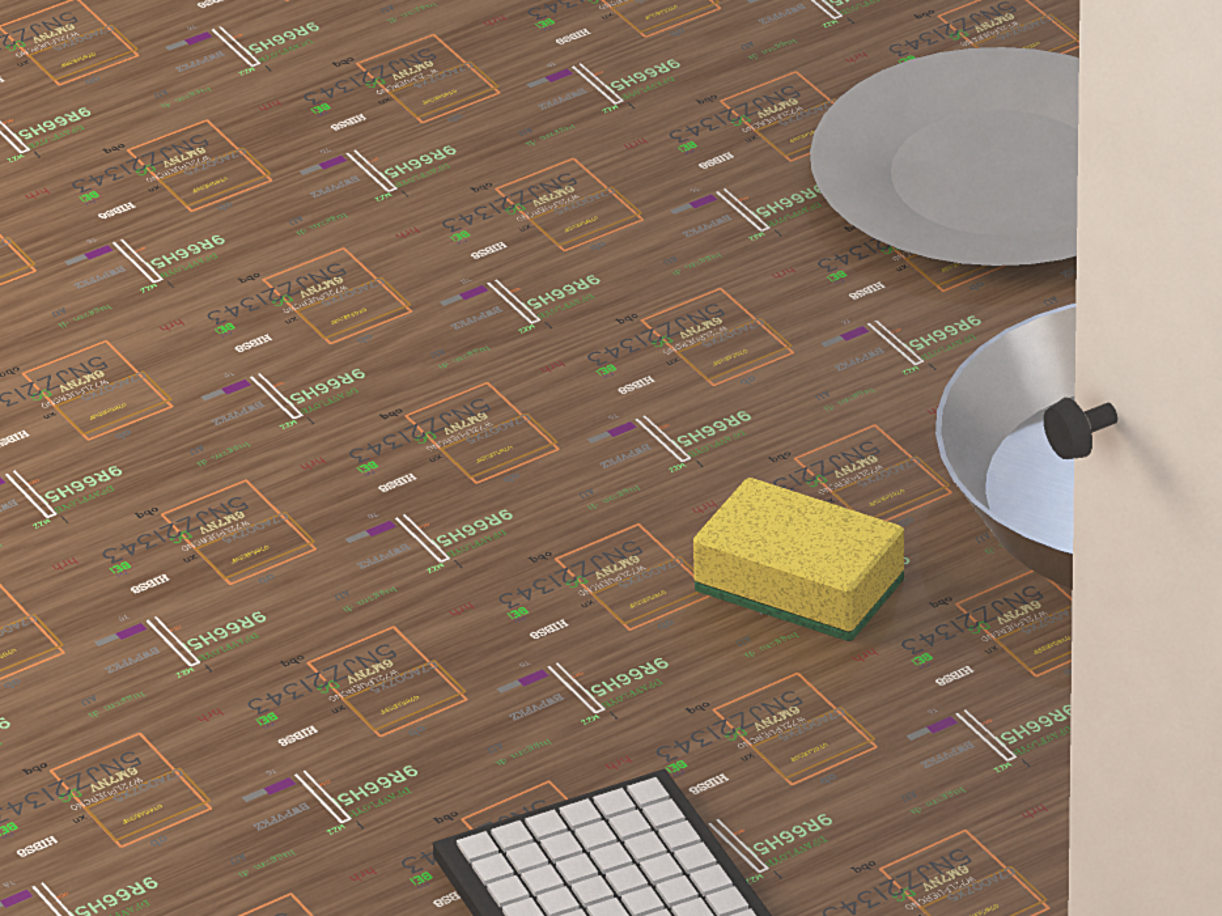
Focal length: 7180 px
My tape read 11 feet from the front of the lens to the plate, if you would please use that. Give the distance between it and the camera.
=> 11 feet
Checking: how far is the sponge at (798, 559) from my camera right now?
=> roughly 10 feet
